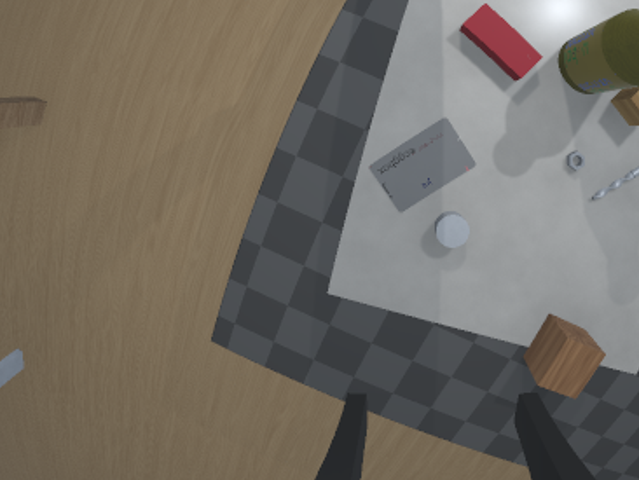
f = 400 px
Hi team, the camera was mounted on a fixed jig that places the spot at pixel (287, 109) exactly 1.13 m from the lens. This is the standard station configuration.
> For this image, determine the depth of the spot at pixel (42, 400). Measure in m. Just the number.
1.73
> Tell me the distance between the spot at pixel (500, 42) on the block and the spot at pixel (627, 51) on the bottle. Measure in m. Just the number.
0.11
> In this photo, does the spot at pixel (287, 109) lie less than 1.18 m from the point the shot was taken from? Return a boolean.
True
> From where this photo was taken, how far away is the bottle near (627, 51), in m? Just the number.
0.17
